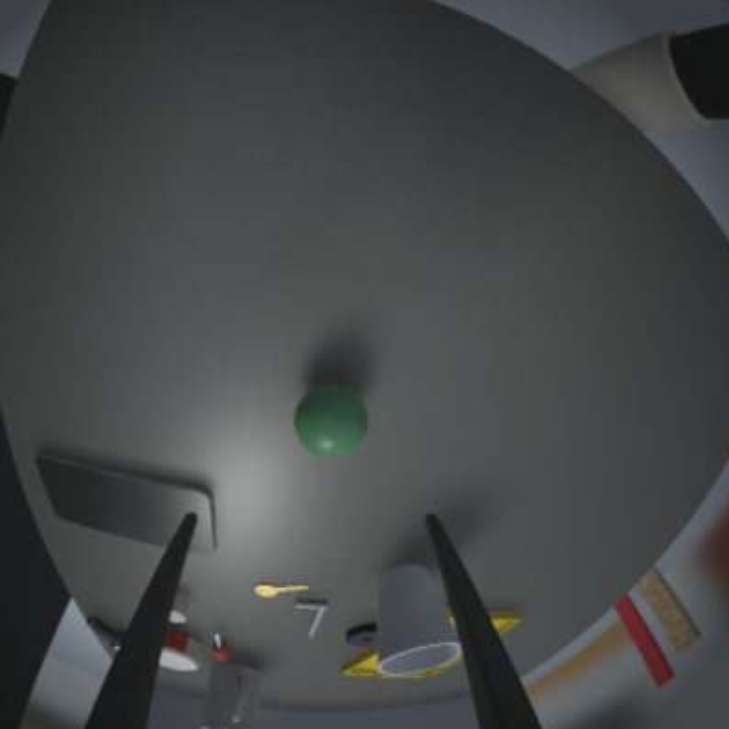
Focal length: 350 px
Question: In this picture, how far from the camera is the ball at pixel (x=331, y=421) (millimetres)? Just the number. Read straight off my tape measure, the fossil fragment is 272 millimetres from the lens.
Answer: 163

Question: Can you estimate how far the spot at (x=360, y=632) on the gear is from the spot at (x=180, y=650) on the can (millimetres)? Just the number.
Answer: 217

